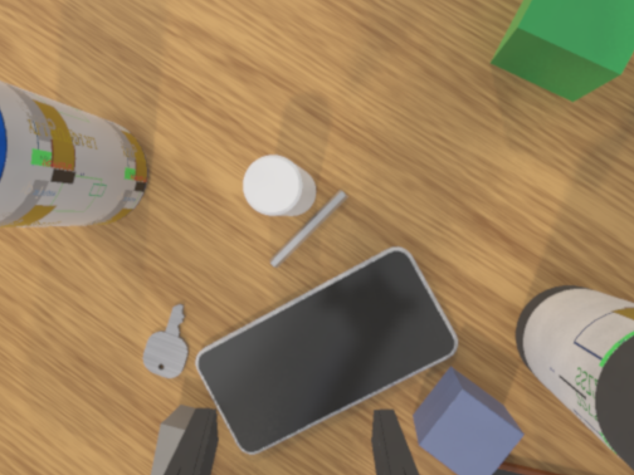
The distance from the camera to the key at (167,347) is 294 mm.
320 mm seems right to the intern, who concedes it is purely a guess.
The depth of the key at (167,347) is 294 mm.
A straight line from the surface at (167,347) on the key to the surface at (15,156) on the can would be 152 mm long.
